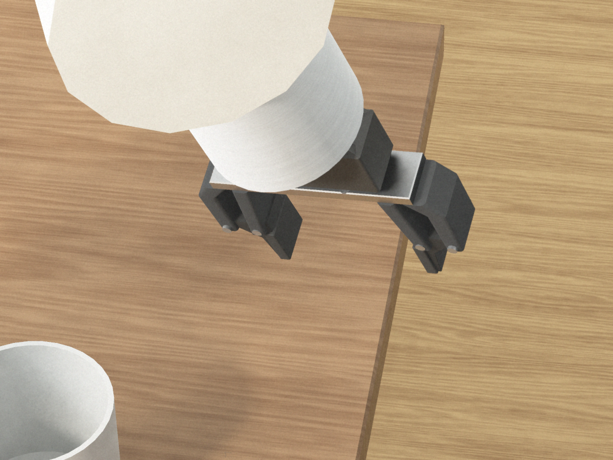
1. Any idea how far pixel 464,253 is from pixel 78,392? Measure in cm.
143.7
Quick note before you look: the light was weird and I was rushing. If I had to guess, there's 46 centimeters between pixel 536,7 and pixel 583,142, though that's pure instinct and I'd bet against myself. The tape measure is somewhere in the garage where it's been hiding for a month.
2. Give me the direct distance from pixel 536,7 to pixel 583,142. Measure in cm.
24
